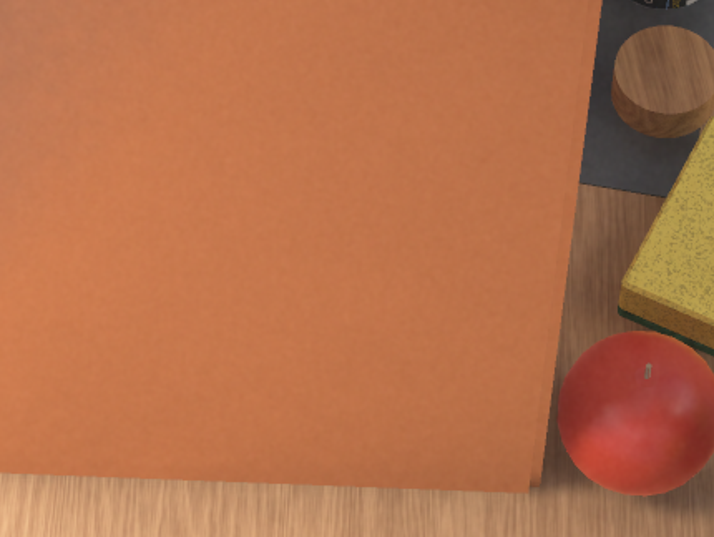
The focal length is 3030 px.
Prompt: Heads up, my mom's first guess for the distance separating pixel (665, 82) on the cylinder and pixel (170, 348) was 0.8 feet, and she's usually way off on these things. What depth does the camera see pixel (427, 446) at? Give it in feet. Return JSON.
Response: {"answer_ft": 4.4}

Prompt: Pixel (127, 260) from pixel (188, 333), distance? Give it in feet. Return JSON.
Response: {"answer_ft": 0.2}

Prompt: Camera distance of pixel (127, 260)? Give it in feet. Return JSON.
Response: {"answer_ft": 4}

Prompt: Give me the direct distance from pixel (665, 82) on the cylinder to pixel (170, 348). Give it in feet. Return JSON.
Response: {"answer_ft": 1.1}

